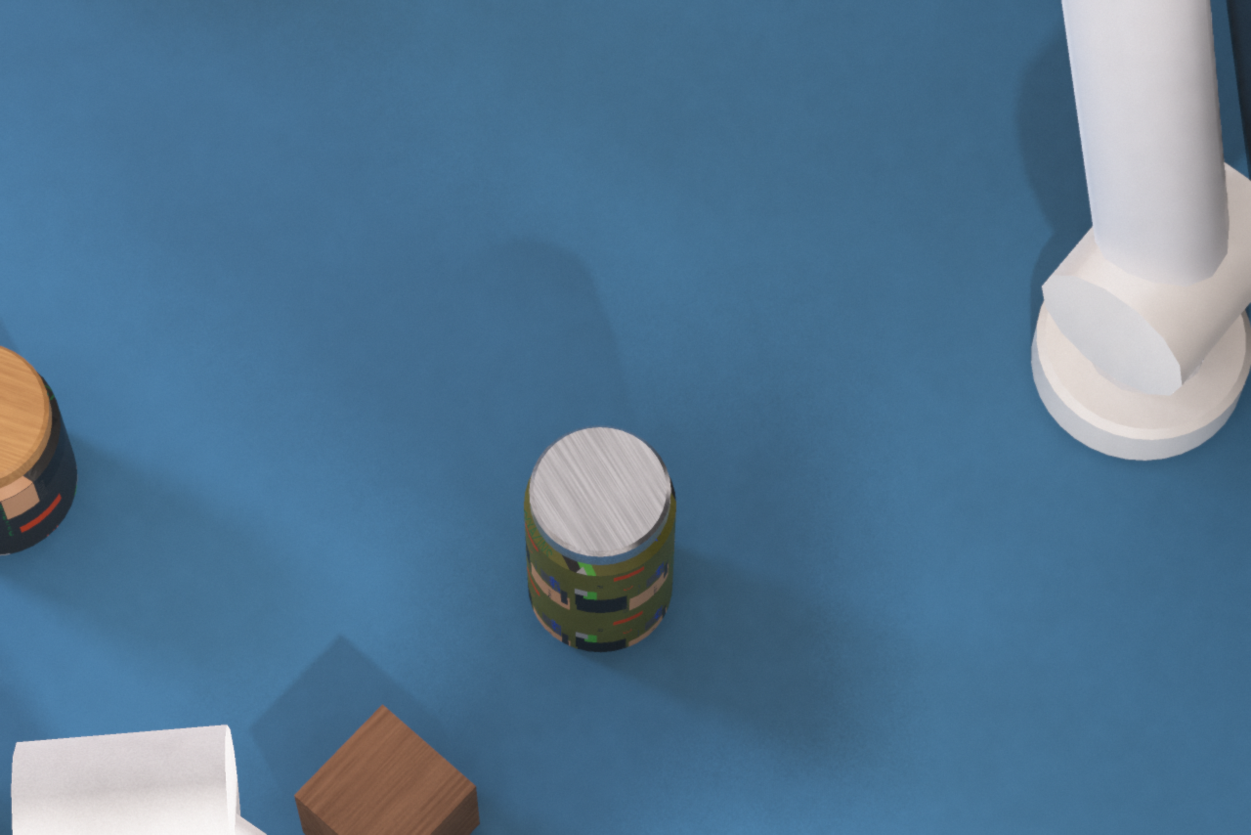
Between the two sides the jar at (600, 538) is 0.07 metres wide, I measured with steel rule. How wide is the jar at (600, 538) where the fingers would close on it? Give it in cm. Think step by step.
True size: about 7.0 cm (from the question)
There's nothing to calculate: the width is 7.0 cm.
